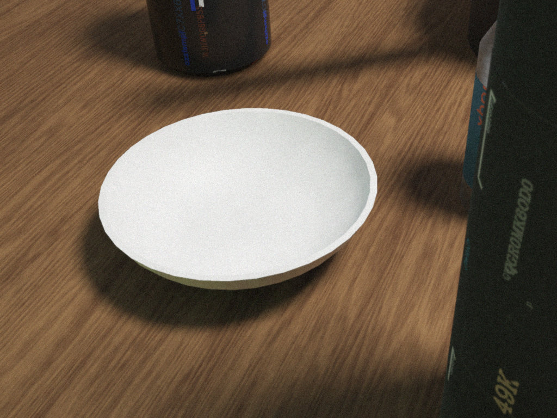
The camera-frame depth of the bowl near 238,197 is 0.36 m.
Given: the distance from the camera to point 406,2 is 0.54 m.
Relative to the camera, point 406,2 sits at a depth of 0.54 m.
